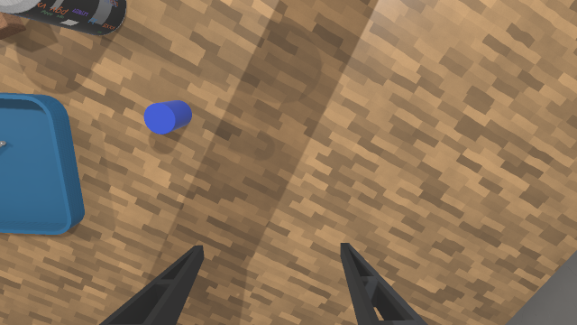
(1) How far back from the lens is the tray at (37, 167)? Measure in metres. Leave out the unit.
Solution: 0.351
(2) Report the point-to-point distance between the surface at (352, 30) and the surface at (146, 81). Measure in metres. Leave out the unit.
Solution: 0.251
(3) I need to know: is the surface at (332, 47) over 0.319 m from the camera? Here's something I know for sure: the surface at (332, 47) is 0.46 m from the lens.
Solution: yep
